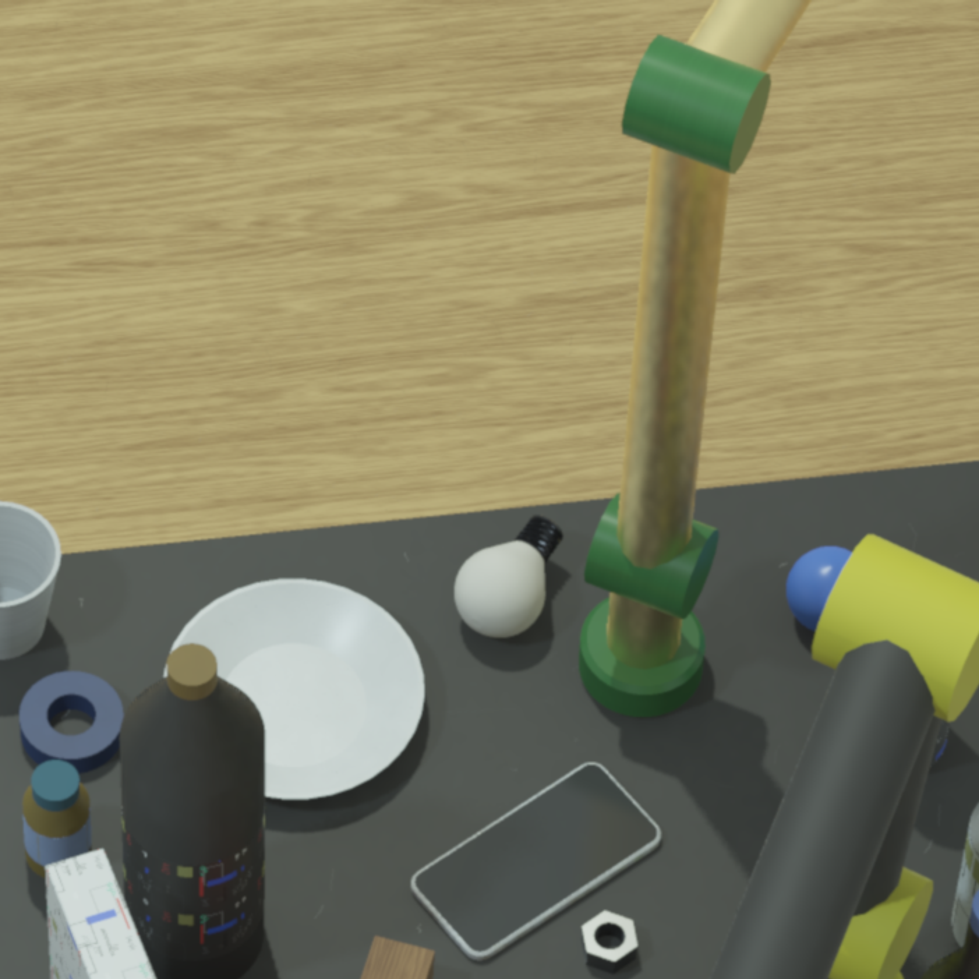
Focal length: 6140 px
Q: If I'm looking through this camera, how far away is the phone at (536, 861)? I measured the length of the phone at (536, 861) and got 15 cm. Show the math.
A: Physical span = 15.0 cm, as given
Edges: (439, 923), (630, 798)
Apparent span = sqrt((630 - 439)^2 + (923 - 798)^2) = 228 px
Depth = focal length * physical span / apparent span = 6140 * 15.0 / 228 = 403.9 cm
